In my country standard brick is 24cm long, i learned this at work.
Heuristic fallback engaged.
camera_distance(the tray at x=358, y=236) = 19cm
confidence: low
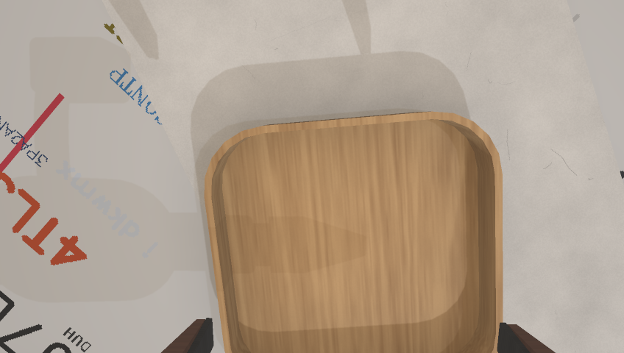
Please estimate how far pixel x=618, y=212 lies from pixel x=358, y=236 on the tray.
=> 14.2cm
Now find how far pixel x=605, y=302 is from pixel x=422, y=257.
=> 10.9cm
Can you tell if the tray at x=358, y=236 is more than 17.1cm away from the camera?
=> Yes
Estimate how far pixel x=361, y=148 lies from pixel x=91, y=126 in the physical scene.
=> 14.7cm
